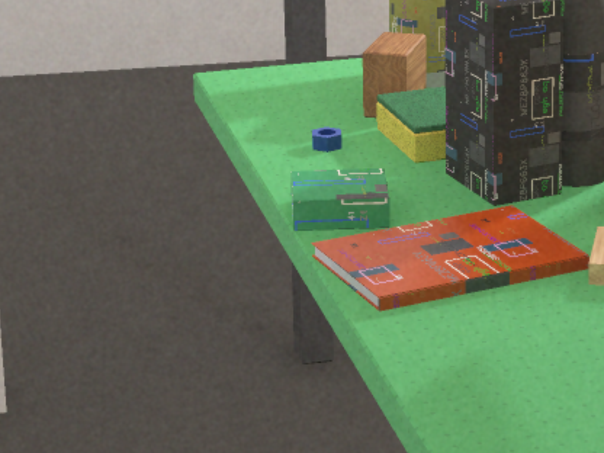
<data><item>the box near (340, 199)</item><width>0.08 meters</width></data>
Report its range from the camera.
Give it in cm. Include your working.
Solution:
True size = 8.0 cm (given)
Opposite edges: (293, 201), (389, 197)
Size in the image = sqrt((389 - 293)^2 + (201 - 197)^2) = 96 px
Focal length: about 2240 px
Distance = focal length * true size / size in the image = 2240 * 8.0 / 96 = 186.7 cm
